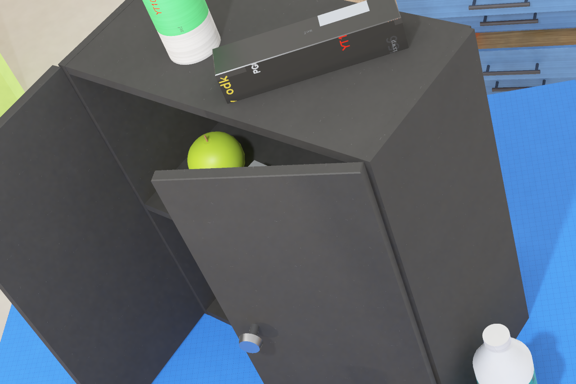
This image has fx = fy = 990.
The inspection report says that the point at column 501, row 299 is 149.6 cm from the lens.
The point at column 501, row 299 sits 149.6 cm from the camera.
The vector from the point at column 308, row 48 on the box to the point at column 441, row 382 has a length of 53.4 cm.
